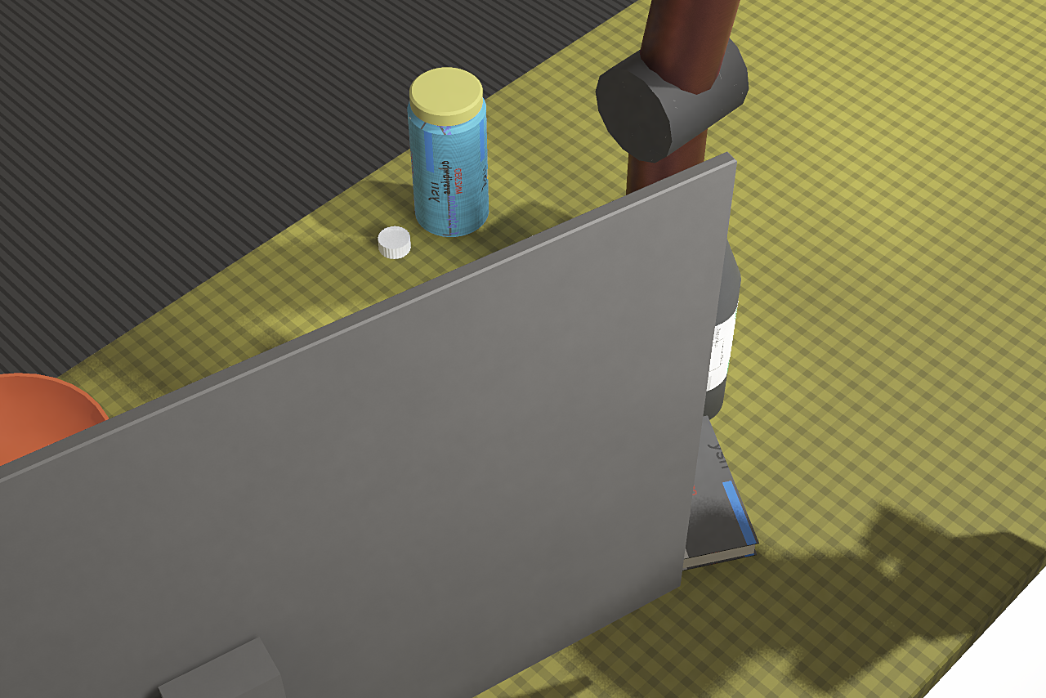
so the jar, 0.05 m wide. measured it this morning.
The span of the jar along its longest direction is 0.12 m.
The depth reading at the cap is 1.09 m.
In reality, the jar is 0.05 m wide.
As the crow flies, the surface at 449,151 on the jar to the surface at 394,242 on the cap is 0.08 m.
